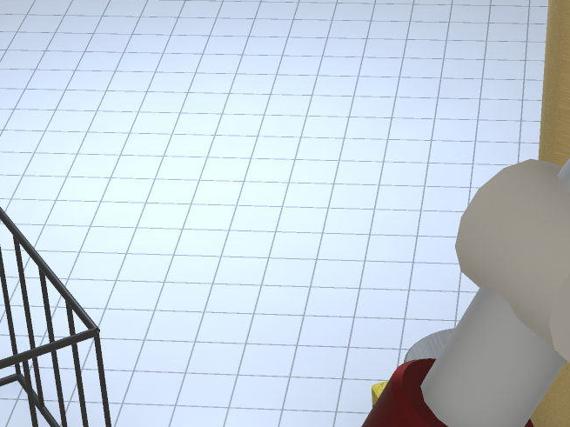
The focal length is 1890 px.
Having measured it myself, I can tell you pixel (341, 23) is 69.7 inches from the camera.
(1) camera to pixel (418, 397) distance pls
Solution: 23.6 inches
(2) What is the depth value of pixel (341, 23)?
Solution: 69.7 inches
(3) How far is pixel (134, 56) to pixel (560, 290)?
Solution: 48 inches
